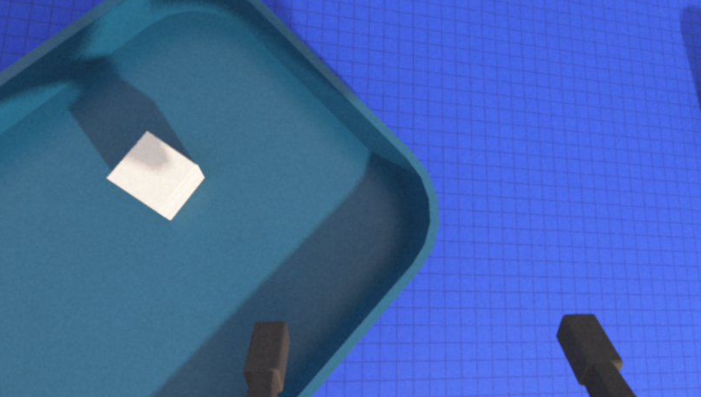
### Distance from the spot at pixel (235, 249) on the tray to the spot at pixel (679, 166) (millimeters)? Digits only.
268

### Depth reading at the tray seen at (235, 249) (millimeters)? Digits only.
200

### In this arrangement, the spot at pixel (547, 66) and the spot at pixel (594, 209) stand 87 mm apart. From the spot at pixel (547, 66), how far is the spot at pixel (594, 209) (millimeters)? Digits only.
87

